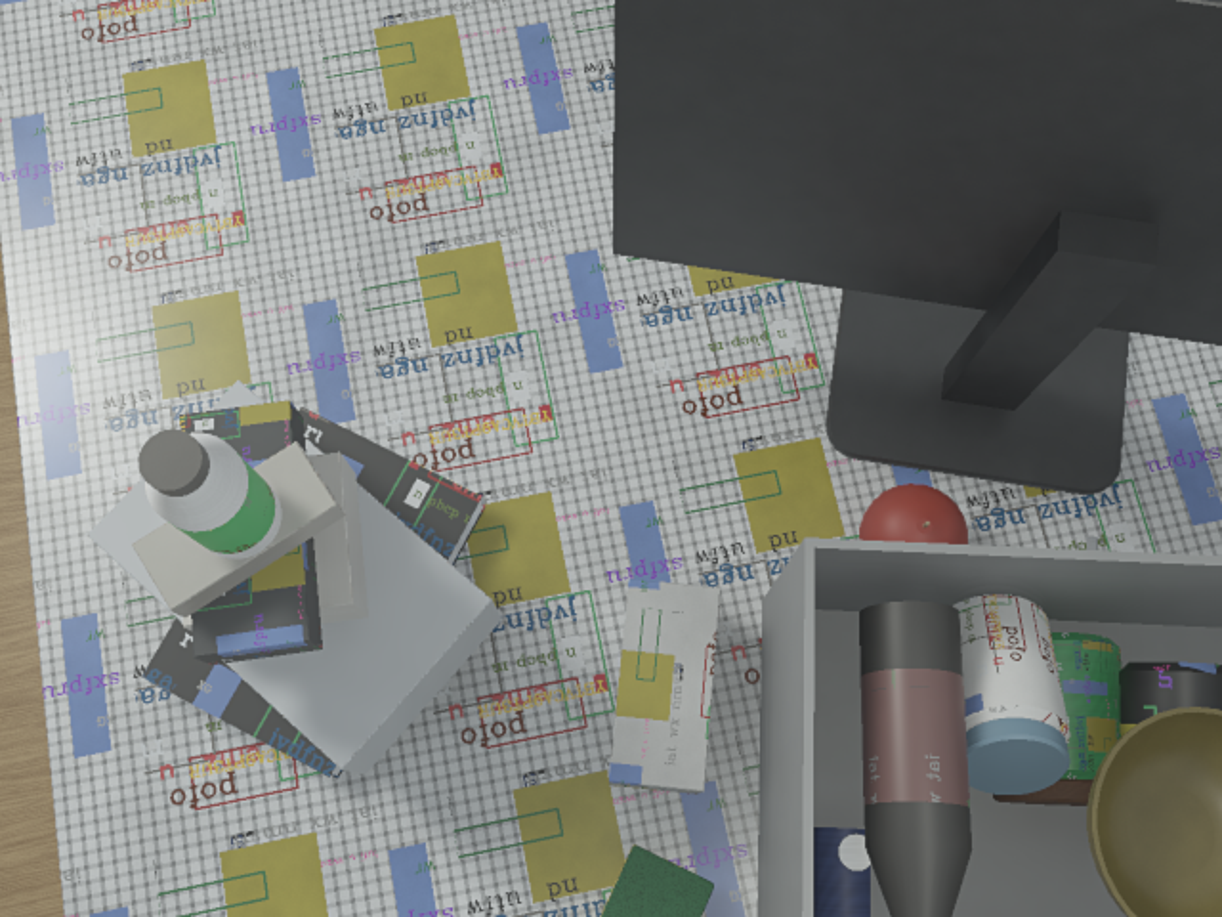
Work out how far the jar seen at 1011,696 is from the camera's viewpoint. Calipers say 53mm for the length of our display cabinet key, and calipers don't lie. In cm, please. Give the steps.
Actual span ≈ 5.7 cm
Opposite edges: (965, 697), (1060, 688)
Span in pixels = √((1060 - 965)² + (697 - 688)²) = 95 px
Focal length ≈ 1340 px
Depth = focal length · actual span / span in pixels = 1340 · 5.7 / 95 = 80.4 cm
